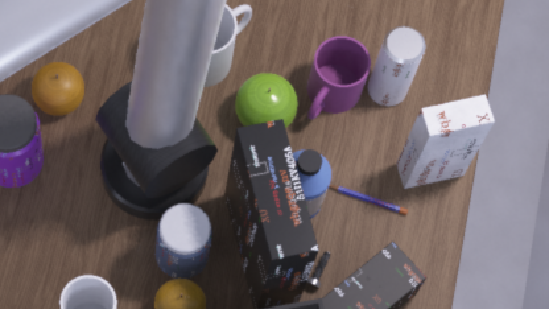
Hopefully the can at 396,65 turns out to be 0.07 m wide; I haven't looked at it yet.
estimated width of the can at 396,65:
0.05 m
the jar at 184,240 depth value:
1.86 m
